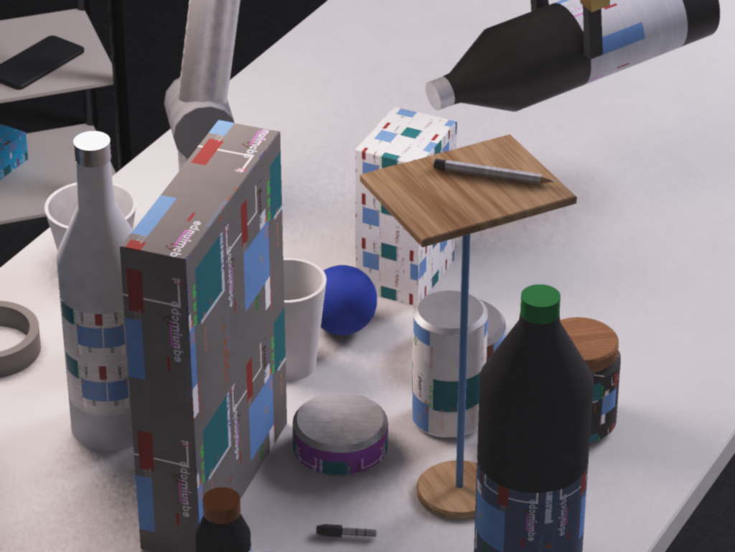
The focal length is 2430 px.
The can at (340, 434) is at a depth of 2.1 m.
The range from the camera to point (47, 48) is 3.8 m.
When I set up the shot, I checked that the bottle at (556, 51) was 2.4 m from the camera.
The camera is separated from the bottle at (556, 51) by 2.4 m.
